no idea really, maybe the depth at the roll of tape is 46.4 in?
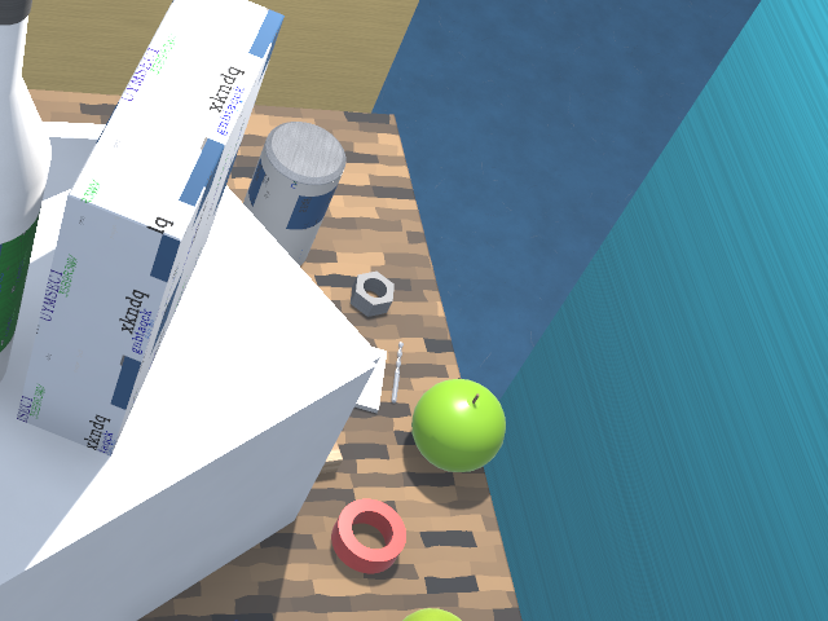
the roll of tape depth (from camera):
46.8 in
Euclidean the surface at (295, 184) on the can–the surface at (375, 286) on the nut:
5.7 in
